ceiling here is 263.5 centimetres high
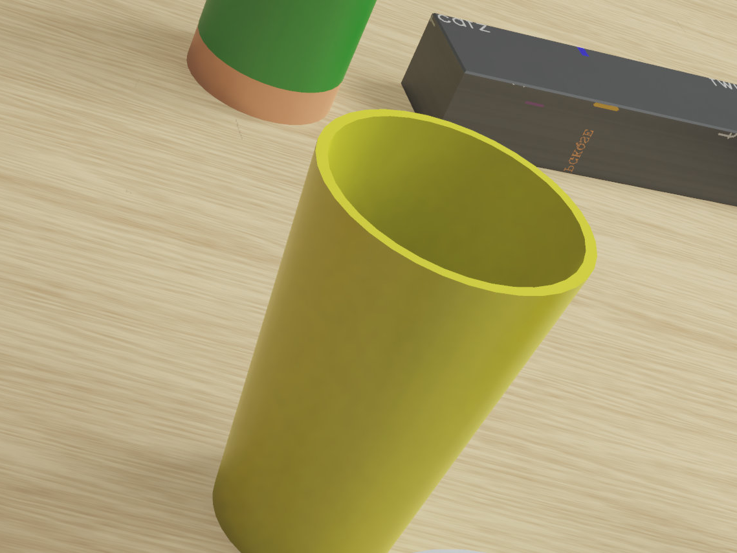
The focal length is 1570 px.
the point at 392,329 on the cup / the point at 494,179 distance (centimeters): 6.7
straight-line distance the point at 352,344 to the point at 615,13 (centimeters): 51
